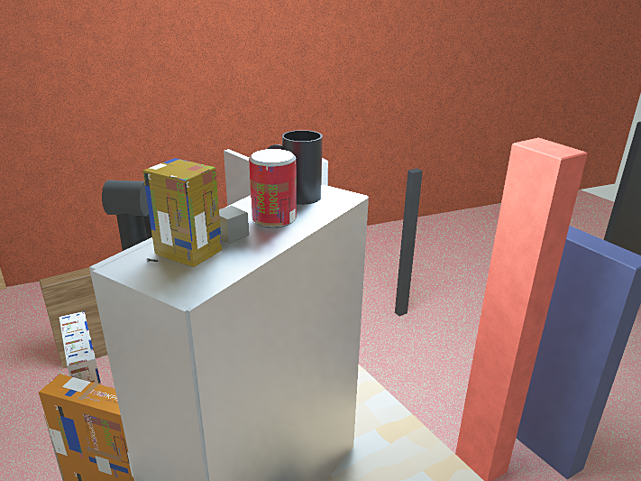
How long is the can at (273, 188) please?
4.9in
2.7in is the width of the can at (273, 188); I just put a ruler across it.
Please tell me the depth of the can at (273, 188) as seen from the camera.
33.6in
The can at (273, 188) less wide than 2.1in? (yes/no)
no
